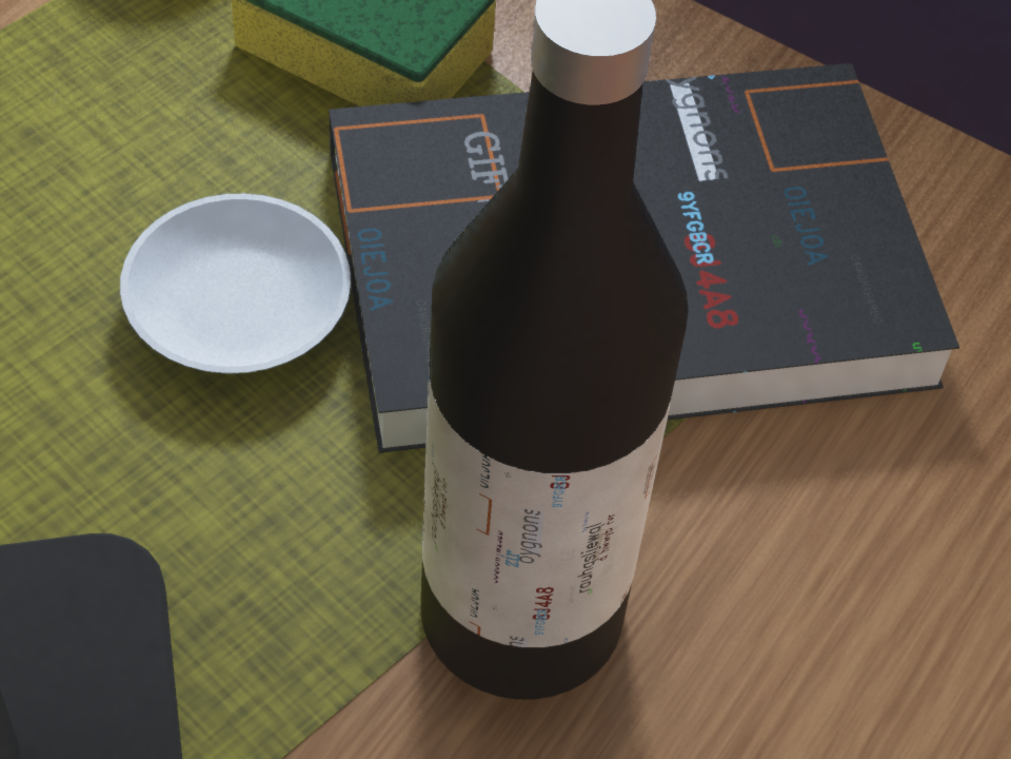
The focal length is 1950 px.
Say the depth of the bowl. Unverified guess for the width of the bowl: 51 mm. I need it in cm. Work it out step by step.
Physical size ~ 9.1 cm
Edges: (121, 283), (350, 283)
Size in the image = 350 - 121 = 229 px
Depth = focal length * physical size / size in the image = 1950 * 9.1 / 229 = 77.5 cm
